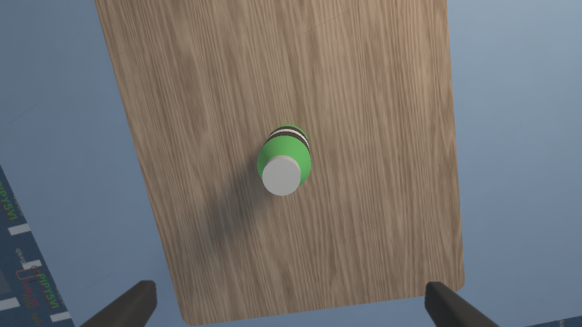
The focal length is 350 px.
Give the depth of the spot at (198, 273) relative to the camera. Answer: approx. 448 millimeters
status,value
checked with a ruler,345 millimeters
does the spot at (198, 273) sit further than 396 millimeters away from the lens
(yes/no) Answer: no
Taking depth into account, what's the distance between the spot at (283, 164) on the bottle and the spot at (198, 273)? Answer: approx. 194 millimeters
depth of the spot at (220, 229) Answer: approx. 333 millimeters
